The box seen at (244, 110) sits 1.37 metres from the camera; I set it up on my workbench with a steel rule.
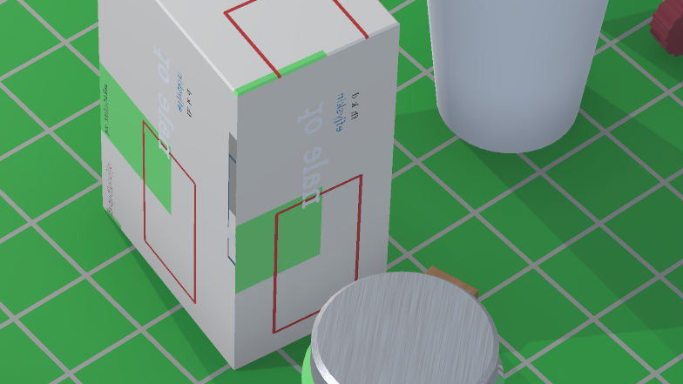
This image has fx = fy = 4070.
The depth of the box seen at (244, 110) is 1.37 metres.
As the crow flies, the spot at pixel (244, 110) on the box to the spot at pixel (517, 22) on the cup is 0.15 metres.
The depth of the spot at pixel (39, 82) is 1.56 metres.
